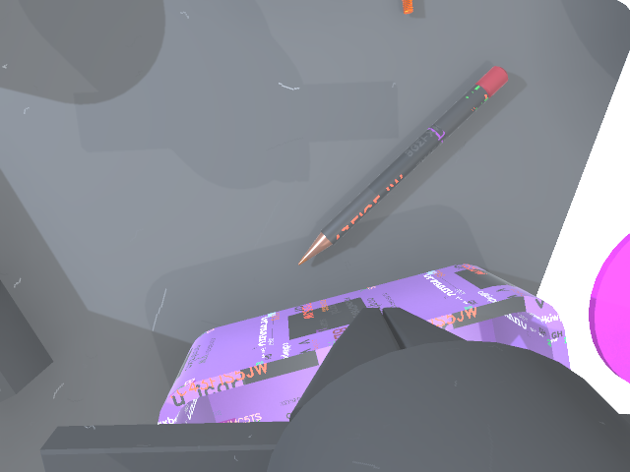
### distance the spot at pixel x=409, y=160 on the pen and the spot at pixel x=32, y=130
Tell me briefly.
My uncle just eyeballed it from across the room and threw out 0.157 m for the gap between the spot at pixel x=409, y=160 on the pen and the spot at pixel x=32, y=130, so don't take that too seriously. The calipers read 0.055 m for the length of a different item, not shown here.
Estimated: 0.152 m.

